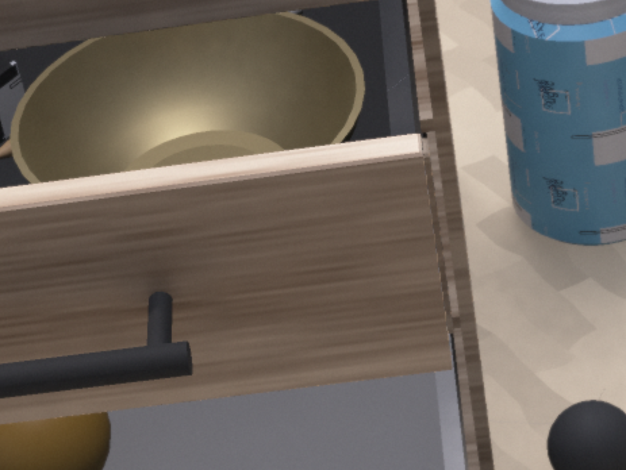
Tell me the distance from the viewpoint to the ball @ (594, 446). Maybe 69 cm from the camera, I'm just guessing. 100.2 cm
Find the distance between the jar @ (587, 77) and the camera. 108.7 cm
